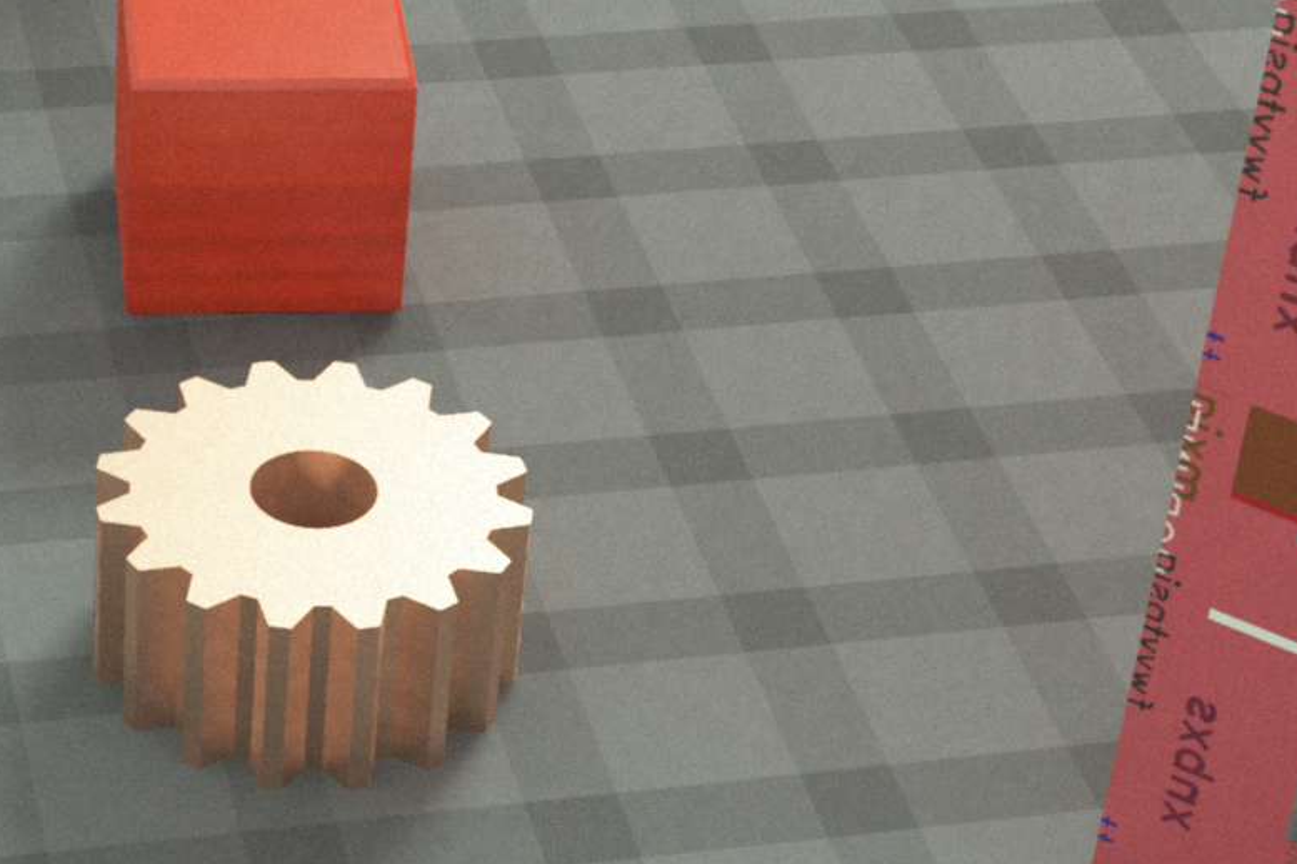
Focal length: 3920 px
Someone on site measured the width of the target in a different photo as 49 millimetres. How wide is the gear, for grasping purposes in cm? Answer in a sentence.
Width-wise, the gear comes in at 4.4 cm.
